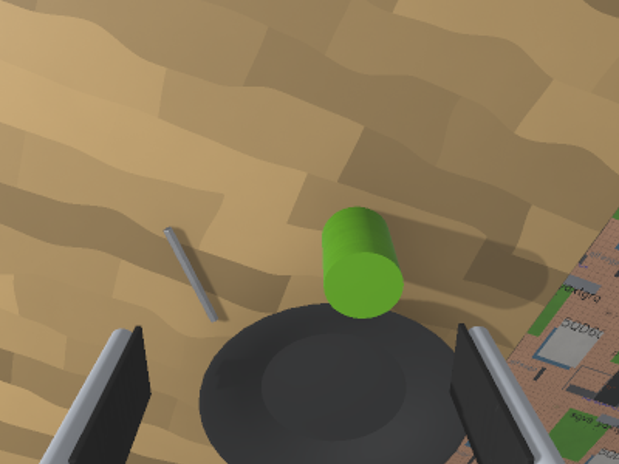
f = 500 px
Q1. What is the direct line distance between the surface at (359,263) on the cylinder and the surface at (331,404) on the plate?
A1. 12.9 cm

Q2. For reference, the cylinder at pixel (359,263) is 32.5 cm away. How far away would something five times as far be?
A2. 162.5 cm

